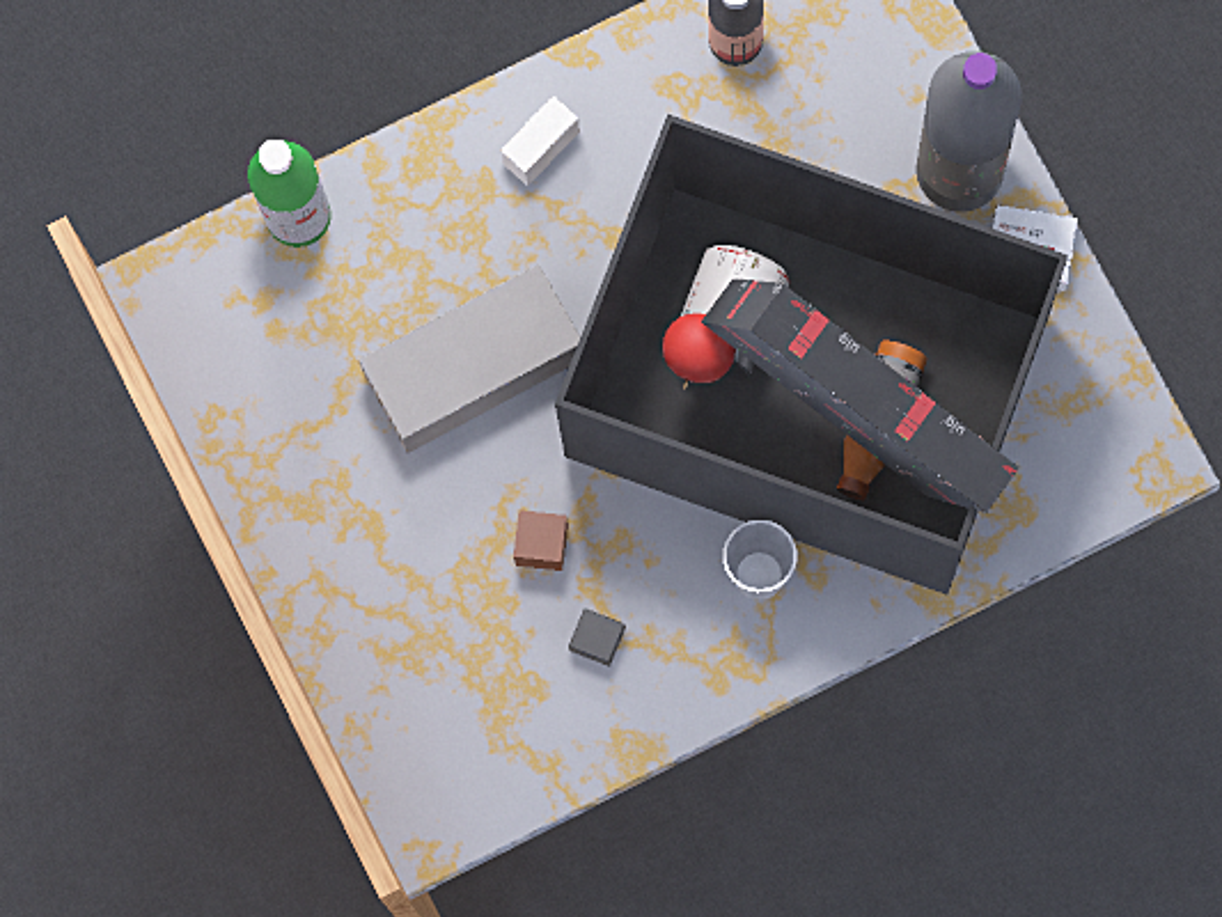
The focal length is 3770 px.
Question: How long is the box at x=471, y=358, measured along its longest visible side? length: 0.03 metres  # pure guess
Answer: 0.2 metres

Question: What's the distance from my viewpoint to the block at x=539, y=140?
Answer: 3.73 metres

